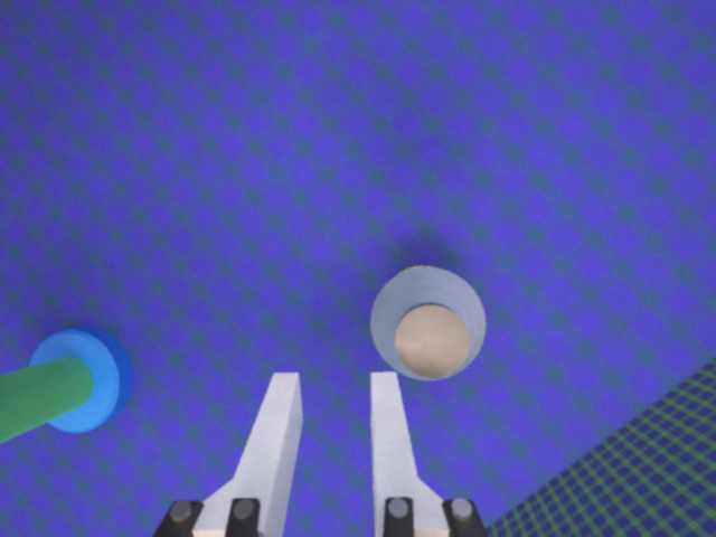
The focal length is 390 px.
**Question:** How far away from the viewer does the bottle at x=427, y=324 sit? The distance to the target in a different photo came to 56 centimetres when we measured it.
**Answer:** Maybe 15.9 centimetres.

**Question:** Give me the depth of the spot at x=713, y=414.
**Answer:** It's roughly 67.5 centimetres from the lens.

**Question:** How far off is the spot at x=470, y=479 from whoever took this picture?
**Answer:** I'd say 31 centimetres.

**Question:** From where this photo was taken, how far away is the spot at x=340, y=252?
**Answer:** About 32.2 centimetres.

